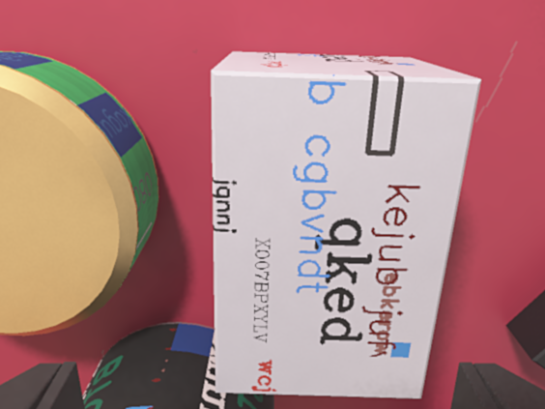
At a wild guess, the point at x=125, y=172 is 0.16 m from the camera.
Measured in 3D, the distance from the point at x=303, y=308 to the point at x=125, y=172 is 0.061 m.
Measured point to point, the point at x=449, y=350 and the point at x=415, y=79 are 0.133 m apart.
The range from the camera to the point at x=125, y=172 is 0.131 m.
